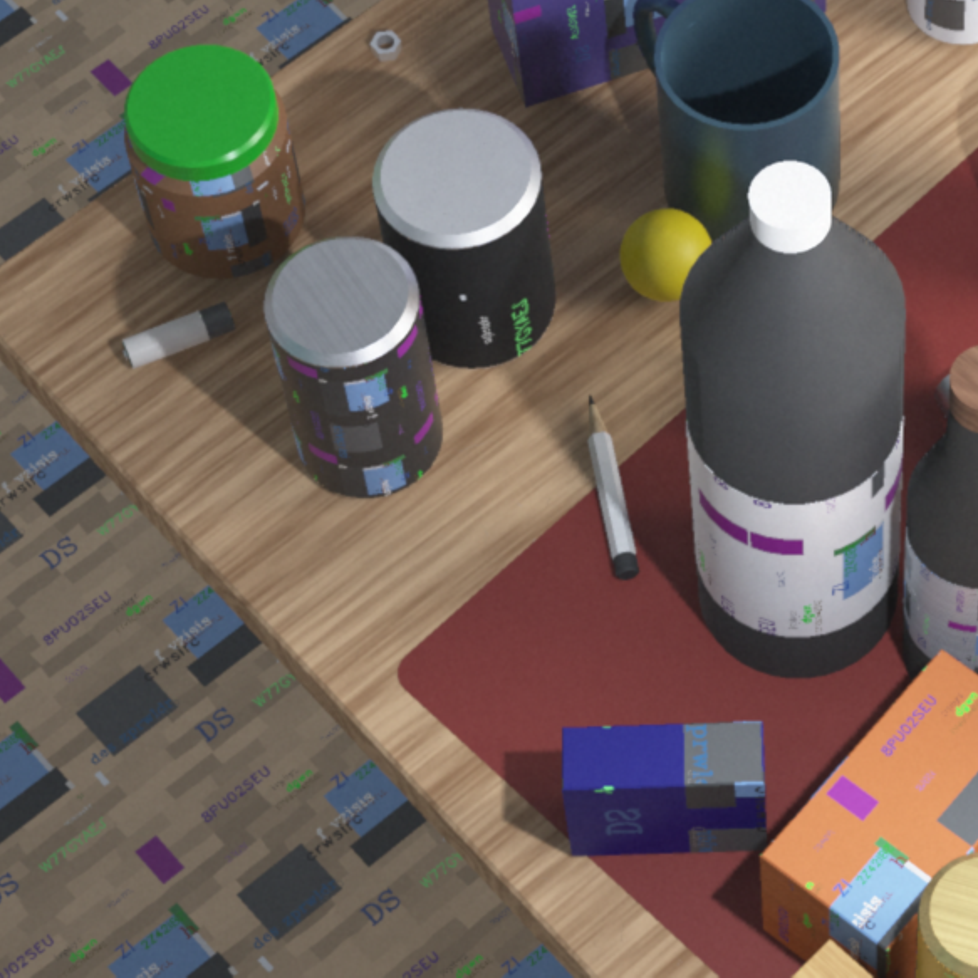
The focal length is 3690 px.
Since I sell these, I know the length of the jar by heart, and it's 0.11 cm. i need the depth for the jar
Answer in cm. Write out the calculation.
0.11 cm can't be right, so I'll go by the picture.
Actual size ≈ 11.1 cm
Opposite edges: (184, 47), (242, 276)
Size in the image = √((242 − 184)² + (276 − 47)²) = 236 px
Depth = focal length × actual size ÷ size in the image = 3690 × 11.1 ÷ 236 = 173.6 cm
